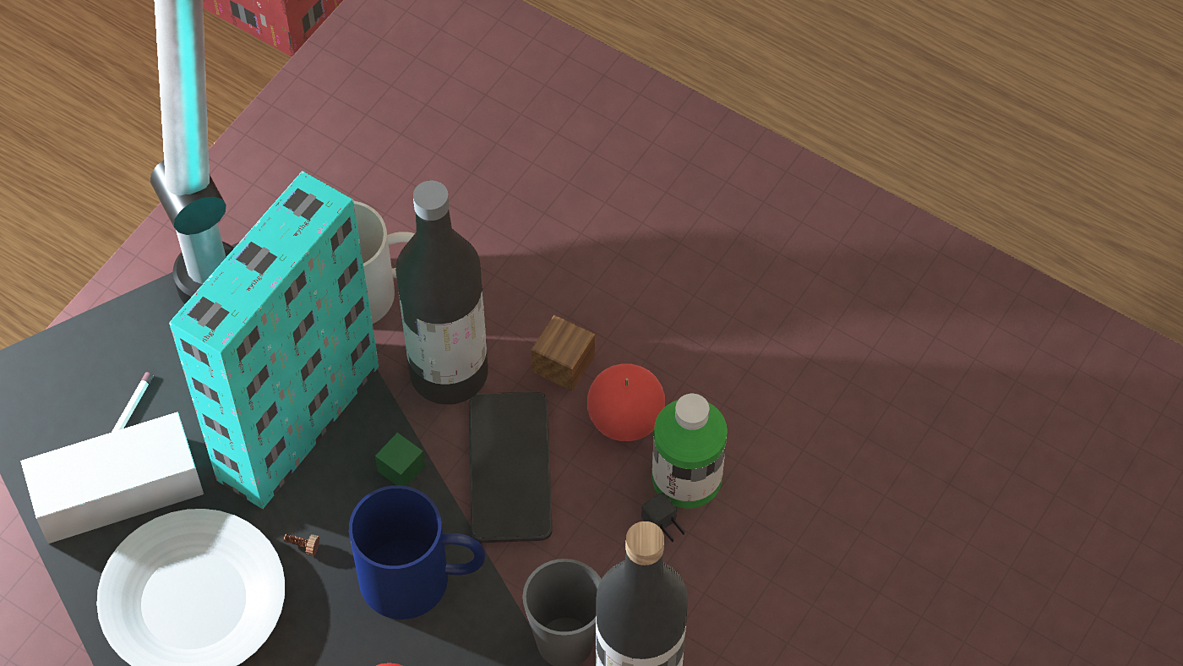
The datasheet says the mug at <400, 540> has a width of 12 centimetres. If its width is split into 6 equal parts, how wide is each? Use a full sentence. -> That comes to 2 centimetres.
